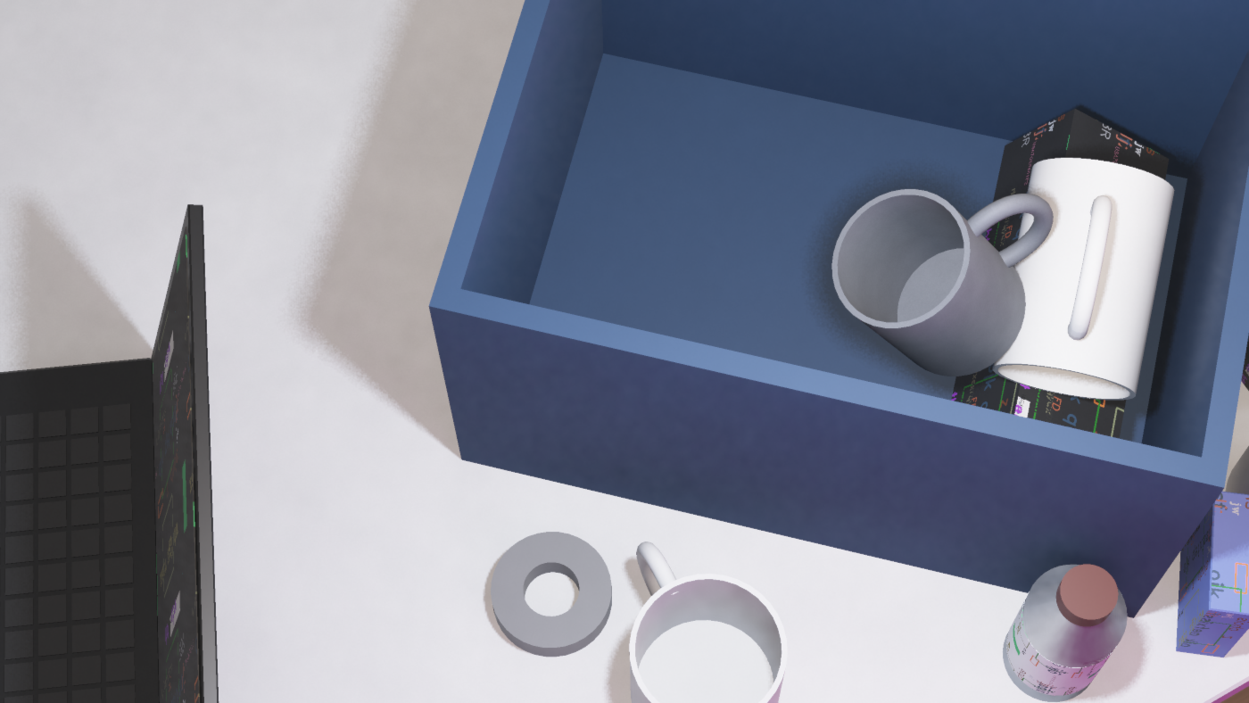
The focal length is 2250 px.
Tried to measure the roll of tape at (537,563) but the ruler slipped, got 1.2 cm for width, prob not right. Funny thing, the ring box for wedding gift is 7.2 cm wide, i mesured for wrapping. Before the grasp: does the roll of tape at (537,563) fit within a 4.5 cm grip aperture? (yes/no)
no
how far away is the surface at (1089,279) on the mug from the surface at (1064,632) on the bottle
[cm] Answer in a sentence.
The distance is about 18.8 cm.
